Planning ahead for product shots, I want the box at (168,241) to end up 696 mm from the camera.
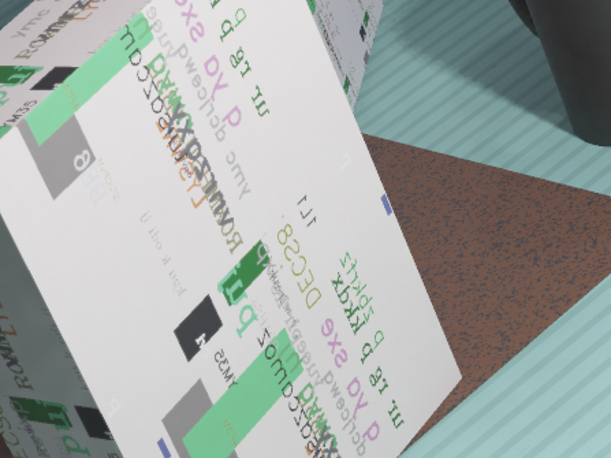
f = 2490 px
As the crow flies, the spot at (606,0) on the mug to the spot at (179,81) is 255 mm.
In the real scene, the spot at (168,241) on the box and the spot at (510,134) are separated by 308 mm, point to point.
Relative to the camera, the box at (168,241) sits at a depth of 820 mm.
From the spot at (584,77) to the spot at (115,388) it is 313 mm.
